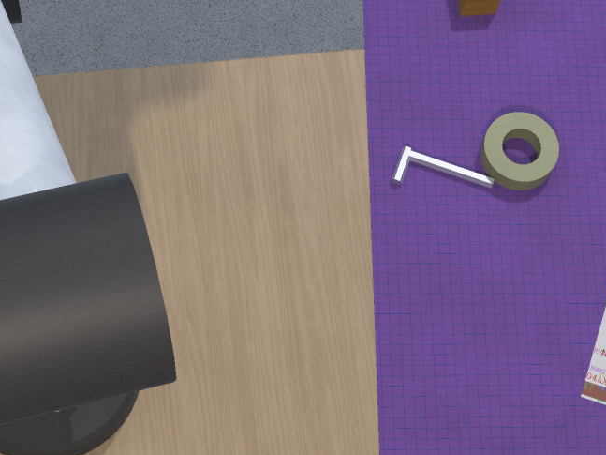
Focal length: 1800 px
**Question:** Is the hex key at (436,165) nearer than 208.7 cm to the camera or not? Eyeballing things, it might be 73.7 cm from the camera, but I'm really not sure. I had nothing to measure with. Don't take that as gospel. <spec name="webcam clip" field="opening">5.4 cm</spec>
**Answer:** Yes.

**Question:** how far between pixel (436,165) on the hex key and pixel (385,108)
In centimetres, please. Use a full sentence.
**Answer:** The 3D distance between pixel (436,165) on the hex key and pixel (385,108) comes to 6.7 cm.

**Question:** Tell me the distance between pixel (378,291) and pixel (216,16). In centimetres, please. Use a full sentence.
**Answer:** The Euclidean distance from pixel (378,291) to pixel (216,16) measures 86.1 cm.

